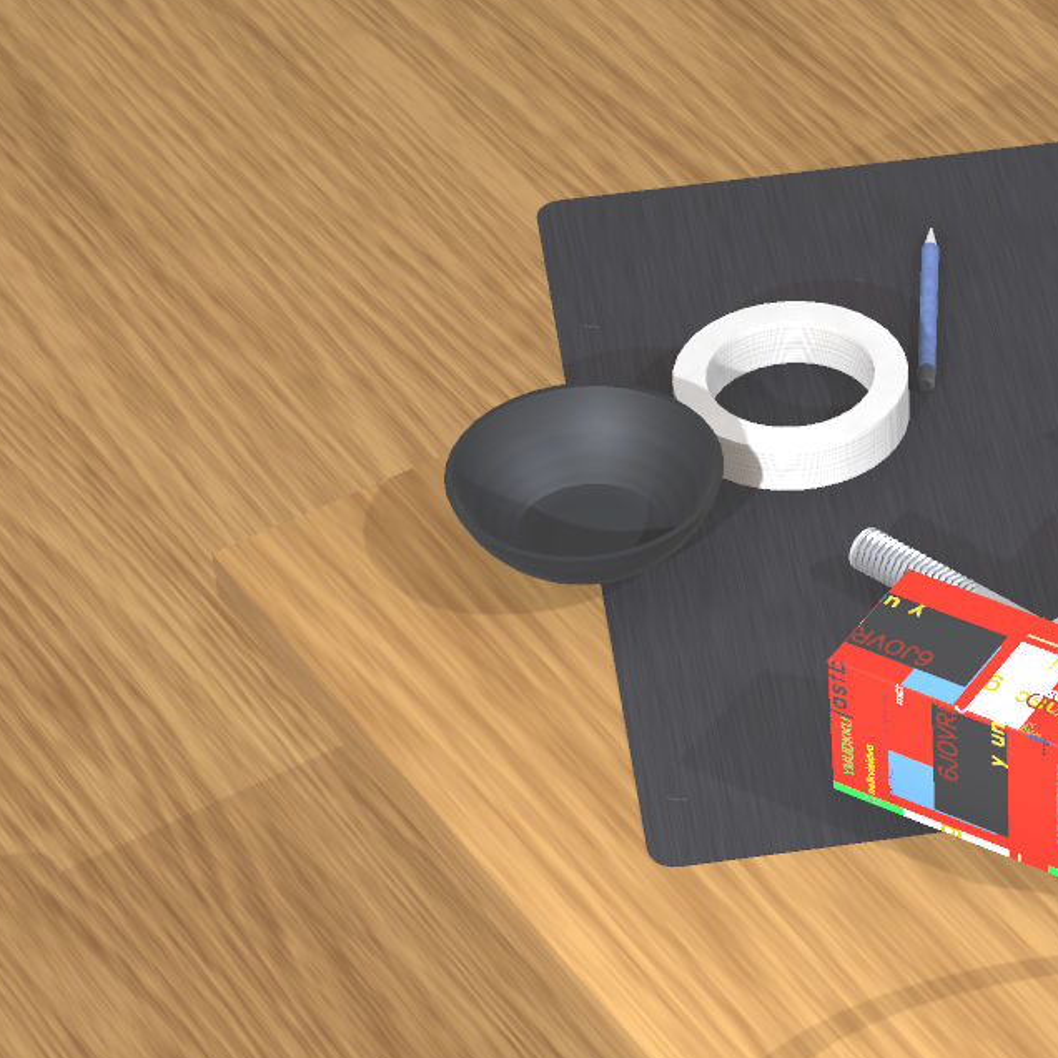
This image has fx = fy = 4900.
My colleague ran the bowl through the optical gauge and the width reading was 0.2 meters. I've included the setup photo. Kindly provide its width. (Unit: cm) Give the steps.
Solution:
True size = 20.0 cm (your figure)
There's nothing to calculate: the width is 20.0 cm.
